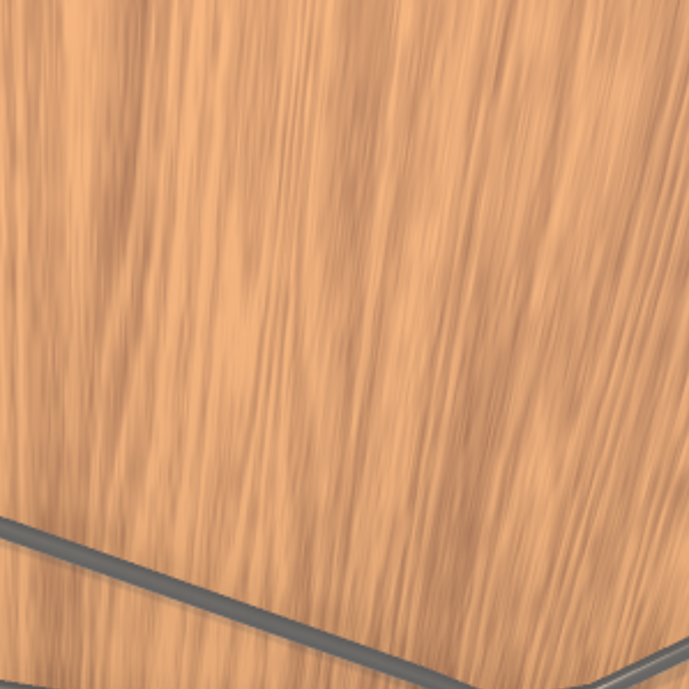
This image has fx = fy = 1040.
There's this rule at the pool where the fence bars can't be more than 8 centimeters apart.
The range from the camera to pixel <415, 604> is 17.2 centimeters.
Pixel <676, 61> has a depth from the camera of 13.7 centimeters.
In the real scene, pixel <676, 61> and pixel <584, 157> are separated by 1.7 centimeters, point to point.
